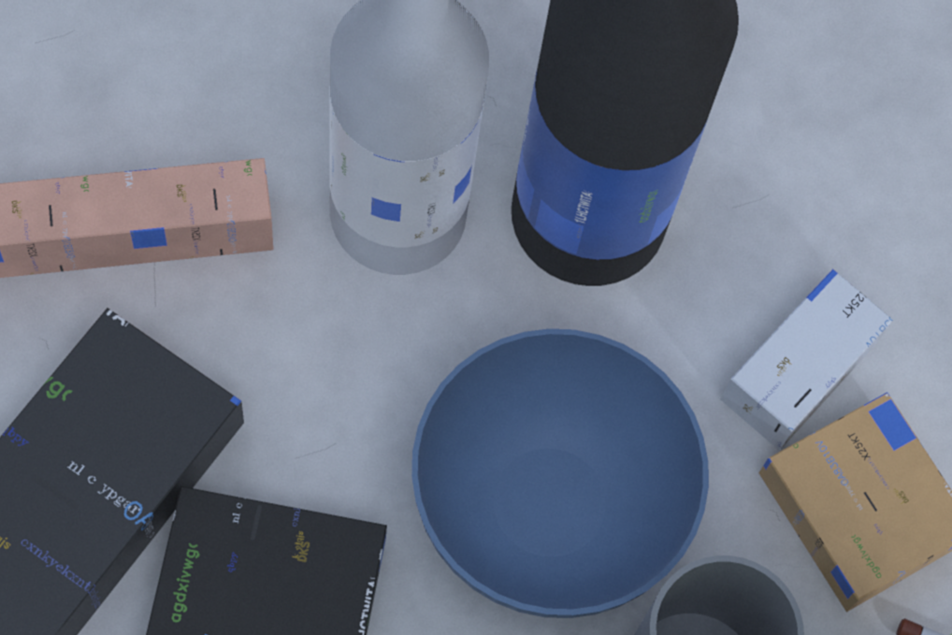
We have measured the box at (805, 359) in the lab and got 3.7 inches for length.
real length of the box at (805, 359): 3.7 inches
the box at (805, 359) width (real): 1.8 inches
